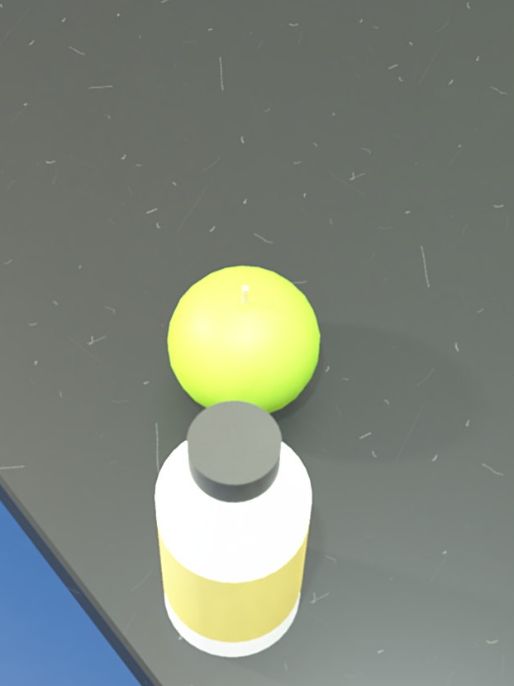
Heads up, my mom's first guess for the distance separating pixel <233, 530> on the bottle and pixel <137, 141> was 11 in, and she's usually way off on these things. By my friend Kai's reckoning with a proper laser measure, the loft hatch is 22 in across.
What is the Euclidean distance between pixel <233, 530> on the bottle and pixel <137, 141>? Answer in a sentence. A straight line from pixel <233, 530> on the bottle to pixel <137, 141> would be 10.7 in long.
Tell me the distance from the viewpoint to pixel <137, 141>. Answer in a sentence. The depth at pixel <137, 141> is 25.5 in.
